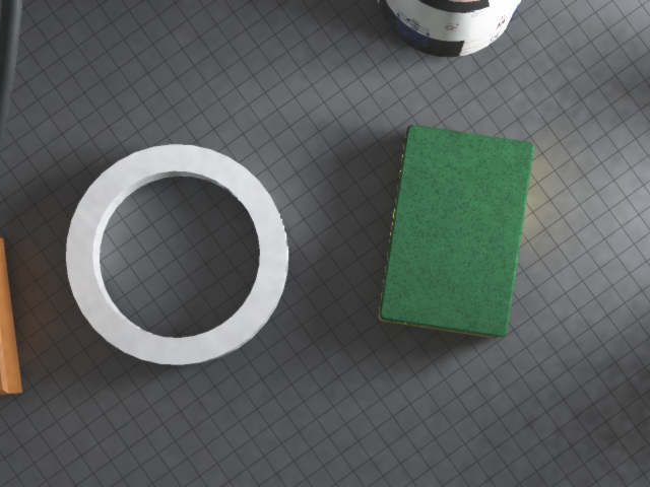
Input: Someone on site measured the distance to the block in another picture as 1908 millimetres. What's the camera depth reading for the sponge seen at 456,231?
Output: The range from the camera to the sponge seen at 456,231 is 911 millimetres.
